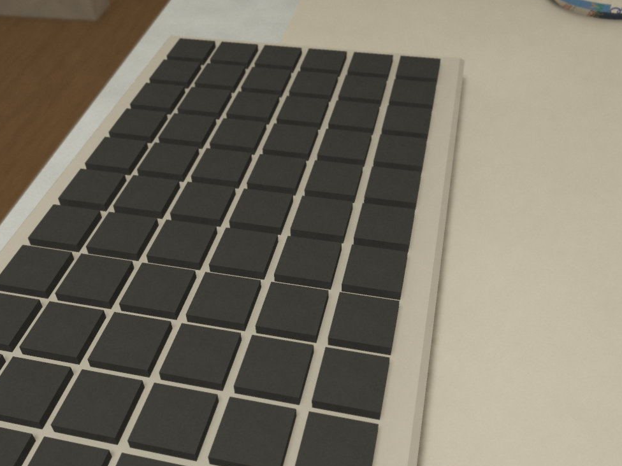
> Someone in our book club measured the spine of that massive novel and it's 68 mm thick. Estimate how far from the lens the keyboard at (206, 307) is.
Around 182 mm
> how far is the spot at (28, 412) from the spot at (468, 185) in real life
Around 160 mm
